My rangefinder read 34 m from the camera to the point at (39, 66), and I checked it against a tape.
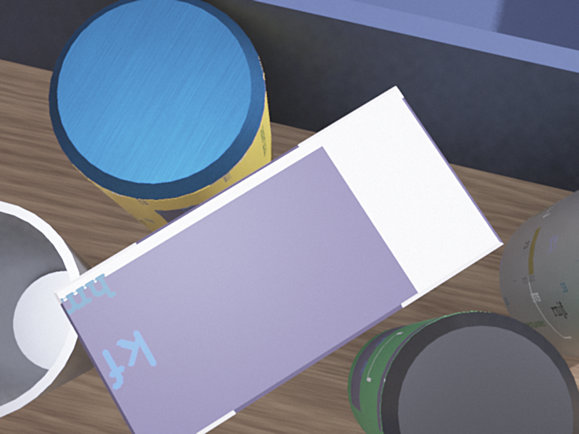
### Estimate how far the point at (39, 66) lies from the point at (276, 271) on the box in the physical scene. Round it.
24 cm

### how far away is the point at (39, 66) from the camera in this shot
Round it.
34 m can't be right. It looks like about 34 cm.

